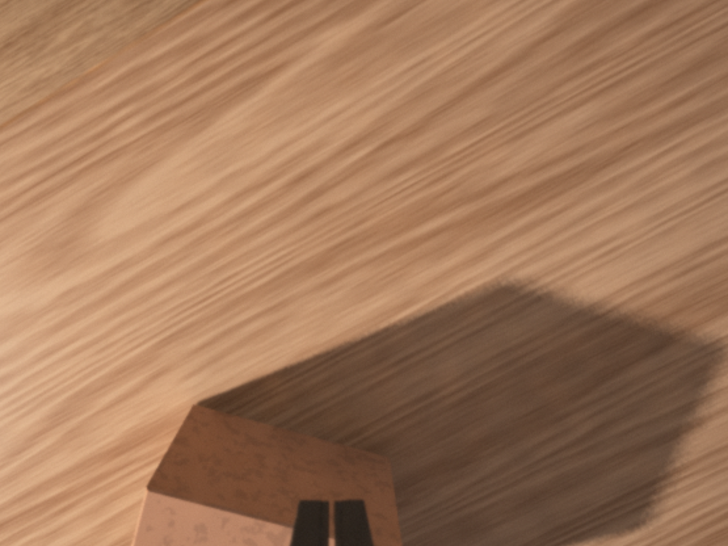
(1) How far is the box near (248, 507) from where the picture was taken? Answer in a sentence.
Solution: The depth of the box near (248, 507) is 6.9 inches.
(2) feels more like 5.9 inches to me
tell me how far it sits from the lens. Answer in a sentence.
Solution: The range from the camera to the box near (248, 507) is 6.9 inches.
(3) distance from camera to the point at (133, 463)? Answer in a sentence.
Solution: In camera coordinates, the point at (133, 463) has a depth of 9 inches.
